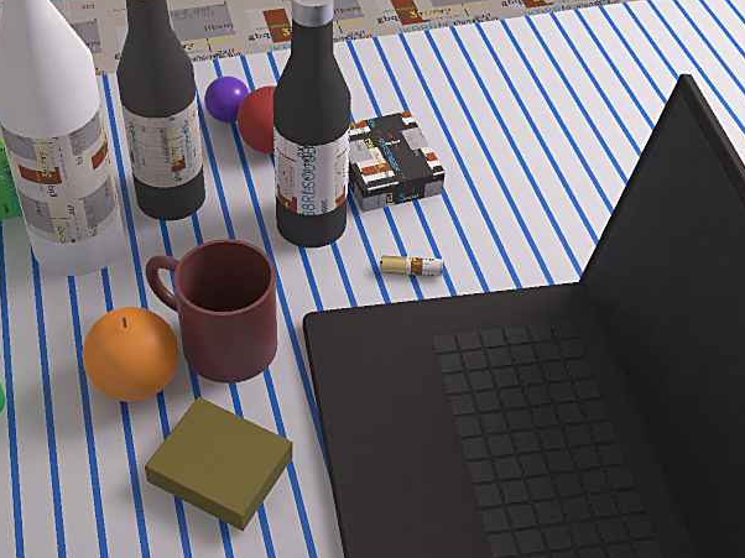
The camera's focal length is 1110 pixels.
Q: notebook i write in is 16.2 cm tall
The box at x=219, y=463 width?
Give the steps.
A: Distance ≈ 77.1 cm
Opposite edges: (168, 435), (270, 488)
Apparent span = √((270 - 168)² + (488 - 435)²) = 115 px
Actual span = distance × apparent span / focal length = 77.1 × 115 / 1110 = 8.0 cm
